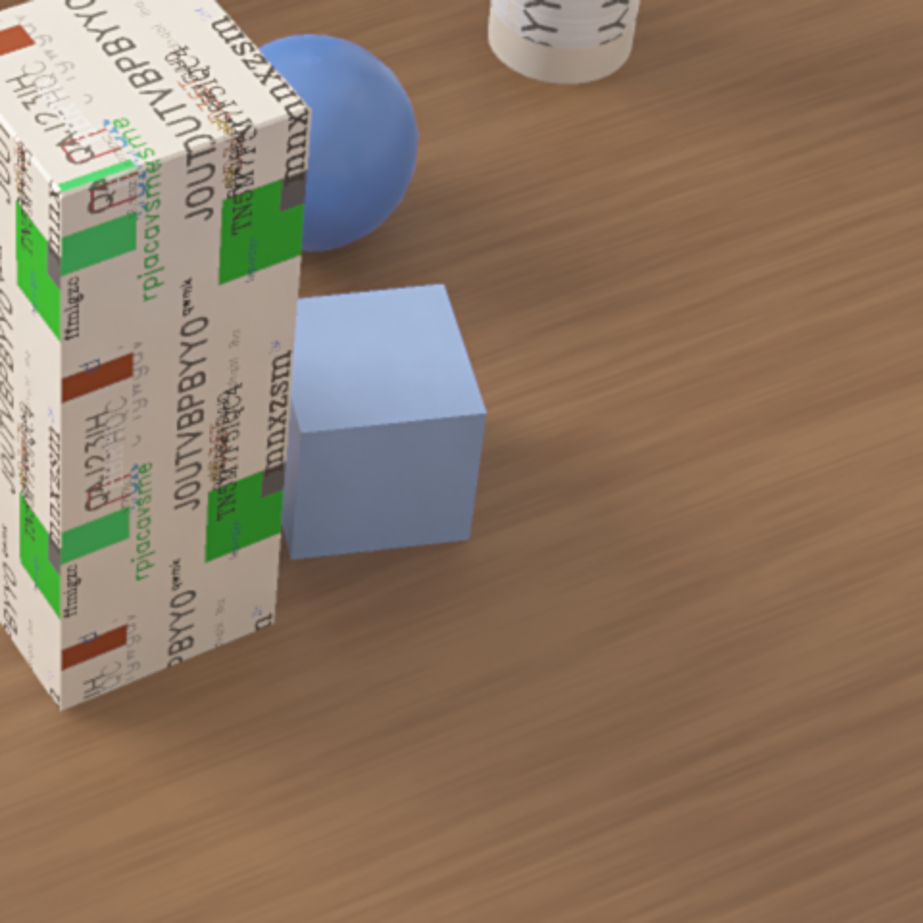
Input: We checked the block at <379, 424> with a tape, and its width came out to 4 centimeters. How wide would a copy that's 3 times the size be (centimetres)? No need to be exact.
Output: It works out to 12 centimeters.
